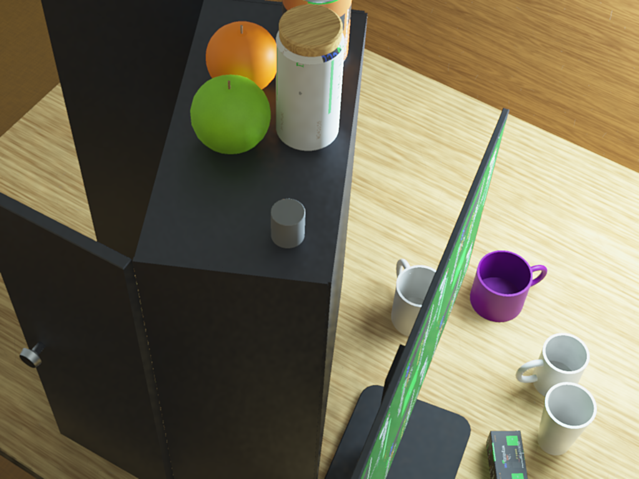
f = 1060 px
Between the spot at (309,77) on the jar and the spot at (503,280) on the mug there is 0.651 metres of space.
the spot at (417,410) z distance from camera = 1.292 metres
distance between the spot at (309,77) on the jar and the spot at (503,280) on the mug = 0.651 metres
